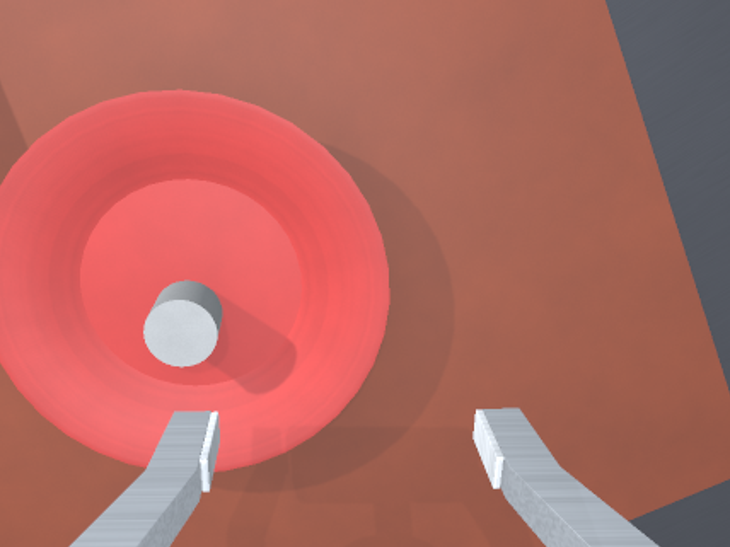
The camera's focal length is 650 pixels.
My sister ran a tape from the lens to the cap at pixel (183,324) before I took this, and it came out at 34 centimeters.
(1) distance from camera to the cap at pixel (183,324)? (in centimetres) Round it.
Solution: 34 centimeters
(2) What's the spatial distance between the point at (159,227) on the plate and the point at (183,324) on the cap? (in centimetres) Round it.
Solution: 6 centimeters
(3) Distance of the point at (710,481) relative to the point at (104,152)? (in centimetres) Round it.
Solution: 44 centimeters
